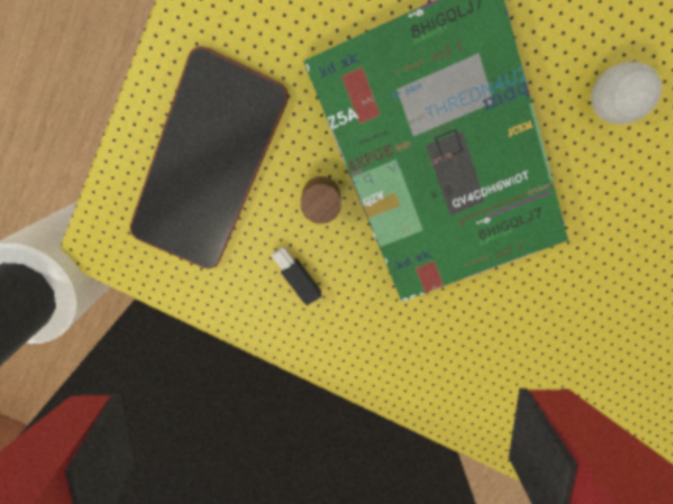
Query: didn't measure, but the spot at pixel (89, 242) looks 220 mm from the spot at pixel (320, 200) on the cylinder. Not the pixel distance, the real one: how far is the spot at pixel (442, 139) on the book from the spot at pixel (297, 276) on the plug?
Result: About 150 mm, straight-line.
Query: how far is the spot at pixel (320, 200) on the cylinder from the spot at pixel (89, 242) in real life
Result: I'd say 195 mm.
